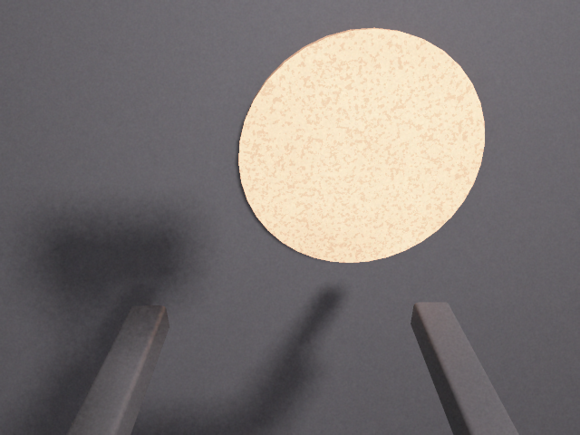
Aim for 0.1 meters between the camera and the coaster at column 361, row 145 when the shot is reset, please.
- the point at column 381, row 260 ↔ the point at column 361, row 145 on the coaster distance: 0.06 meters.
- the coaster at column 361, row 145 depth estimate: 0.16 meters.
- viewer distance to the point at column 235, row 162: 0.16 meters.
